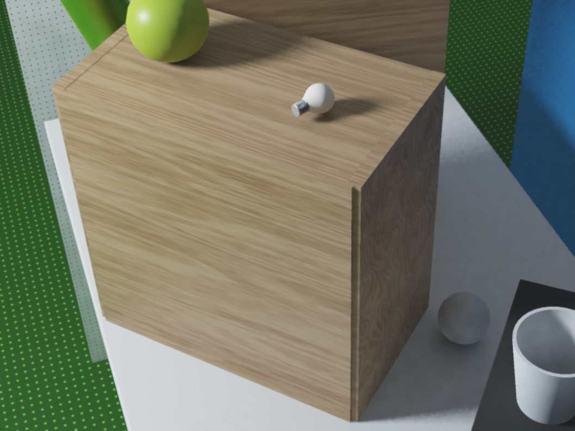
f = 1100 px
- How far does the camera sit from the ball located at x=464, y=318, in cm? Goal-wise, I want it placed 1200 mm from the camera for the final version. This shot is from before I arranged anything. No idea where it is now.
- Approx. 115.3 cm
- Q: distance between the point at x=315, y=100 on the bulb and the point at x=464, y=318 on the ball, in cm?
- Approx. 32.5 cm
